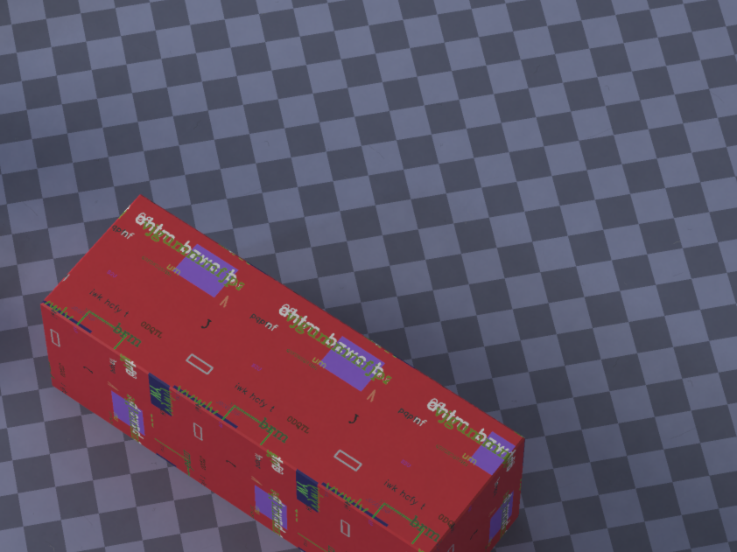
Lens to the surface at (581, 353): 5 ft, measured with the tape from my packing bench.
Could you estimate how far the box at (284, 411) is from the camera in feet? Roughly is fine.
5 ft
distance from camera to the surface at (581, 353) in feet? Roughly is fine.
5 ft
